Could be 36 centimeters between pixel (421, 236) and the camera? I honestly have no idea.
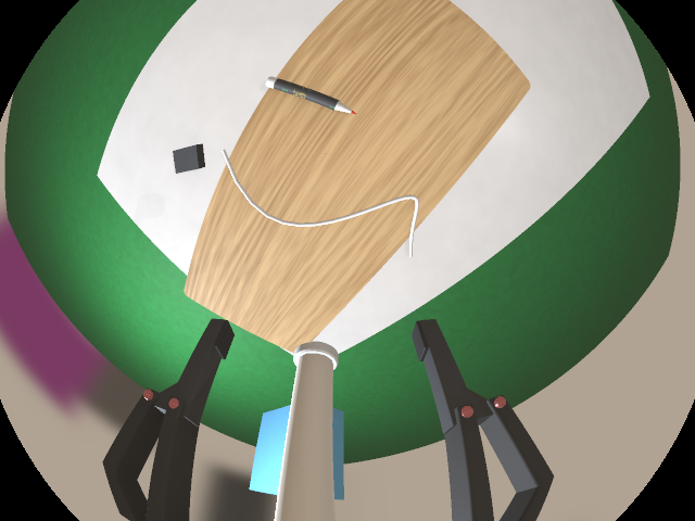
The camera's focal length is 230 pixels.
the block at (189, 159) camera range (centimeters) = 24
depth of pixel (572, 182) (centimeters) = 26
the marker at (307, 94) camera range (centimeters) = 21
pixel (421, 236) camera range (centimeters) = 32
